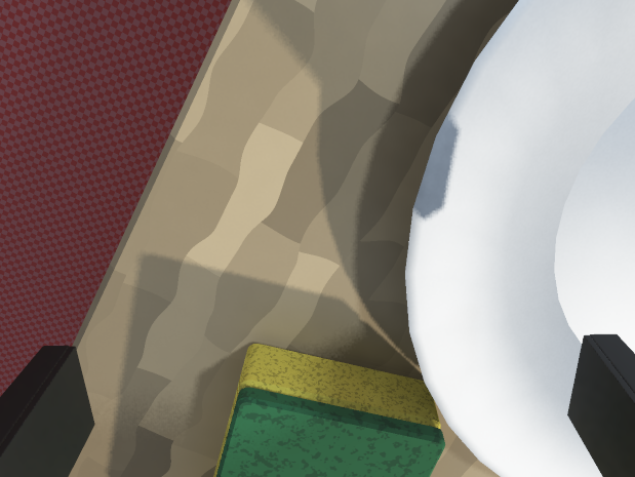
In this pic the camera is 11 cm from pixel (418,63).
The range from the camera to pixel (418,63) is 11 cm.
